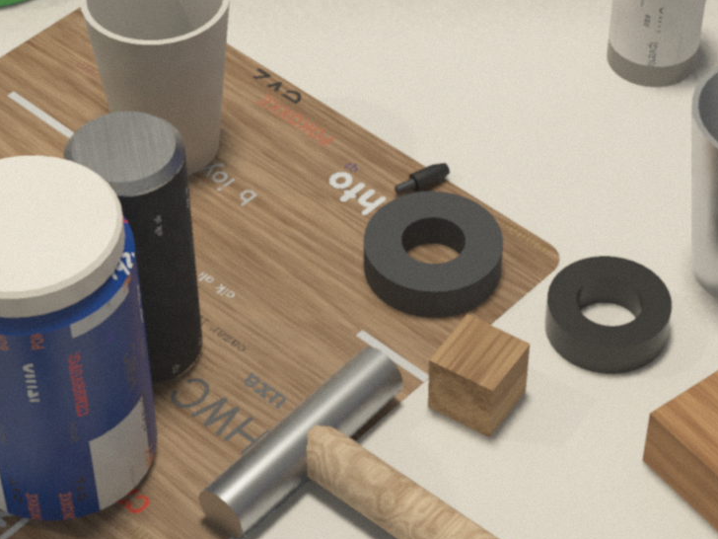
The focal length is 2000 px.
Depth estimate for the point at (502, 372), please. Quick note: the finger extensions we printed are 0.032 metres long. 0.912 metres
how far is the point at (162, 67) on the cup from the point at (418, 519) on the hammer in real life 0.266 metres
